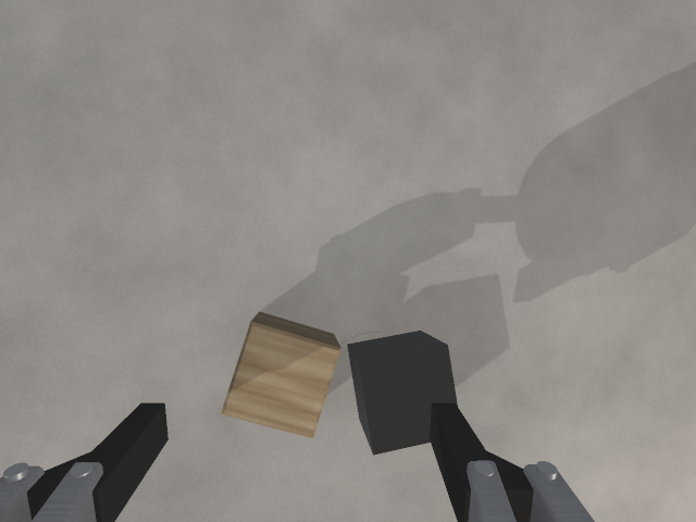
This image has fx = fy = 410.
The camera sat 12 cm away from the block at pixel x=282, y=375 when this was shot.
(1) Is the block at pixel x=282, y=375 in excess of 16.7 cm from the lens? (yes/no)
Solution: no
